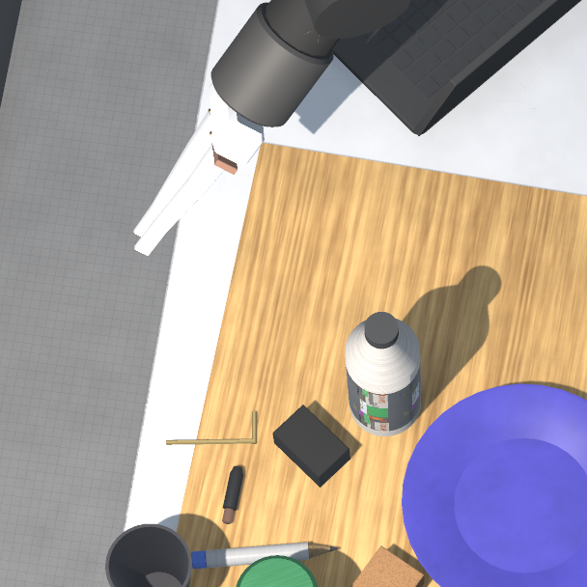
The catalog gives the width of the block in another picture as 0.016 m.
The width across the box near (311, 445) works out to 0.04 m.
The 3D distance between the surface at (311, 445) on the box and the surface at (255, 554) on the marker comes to 0.11 m.
